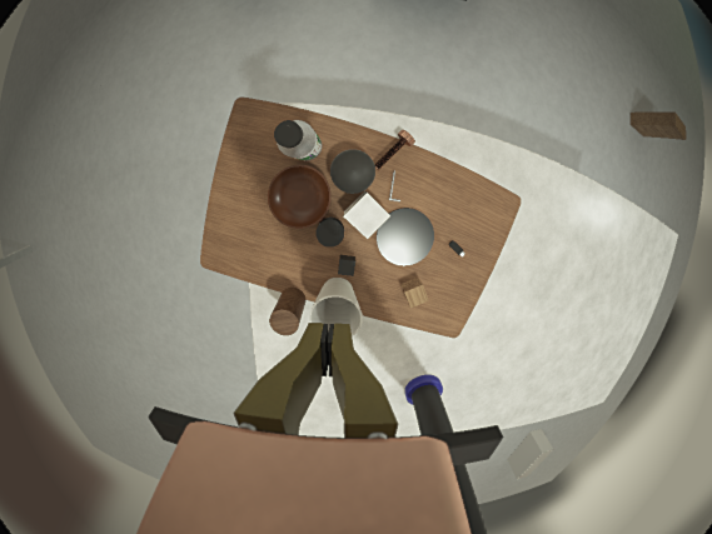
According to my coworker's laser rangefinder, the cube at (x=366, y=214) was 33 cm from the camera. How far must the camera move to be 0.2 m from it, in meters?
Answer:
0.13 m.
